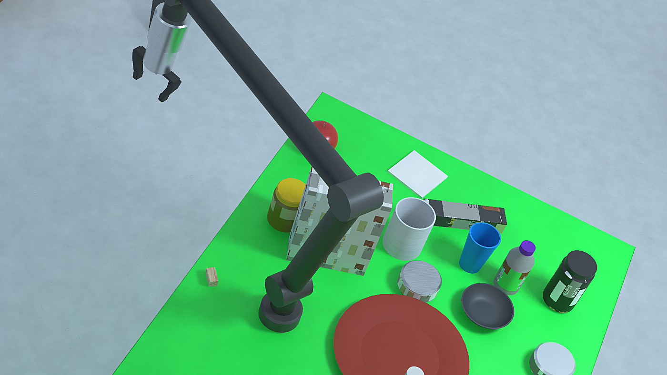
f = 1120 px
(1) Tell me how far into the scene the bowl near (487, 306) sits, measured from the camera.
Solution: 2.24 meters.
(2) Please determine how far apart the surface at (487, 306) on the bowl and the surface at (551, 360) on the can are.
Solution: 0.17 meters.
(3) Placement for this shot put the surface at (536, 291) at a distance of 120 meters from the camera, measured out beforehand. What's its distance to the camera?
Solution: I think there's been a mix-up: it looks like 2.3 meters, not 120 meters.
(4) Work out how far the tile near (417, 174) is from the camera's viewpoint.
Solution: 2.44 meters.
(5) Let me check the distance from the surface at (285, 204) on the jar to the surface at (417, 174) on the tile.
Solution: 0.38 meters.
